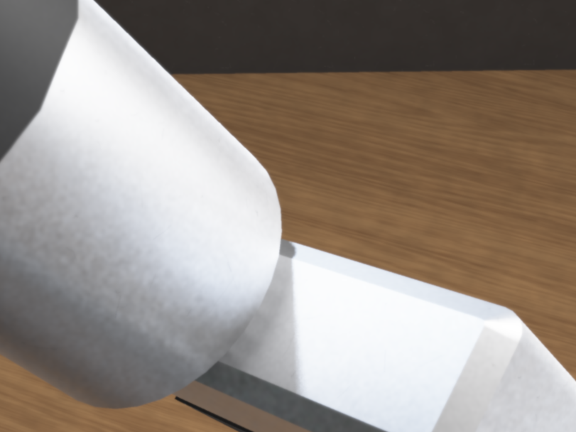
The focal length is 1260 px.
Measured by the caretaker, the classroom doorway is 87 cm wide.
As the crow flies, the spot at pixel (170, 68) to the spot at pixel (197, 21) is 13.2 cm.
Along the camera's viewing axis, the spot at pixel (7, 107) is 14.8 cm out.
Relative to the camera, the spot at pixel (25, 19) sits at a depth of 14.9 cm.
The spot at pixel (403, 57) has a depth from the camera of 284.2 cm.
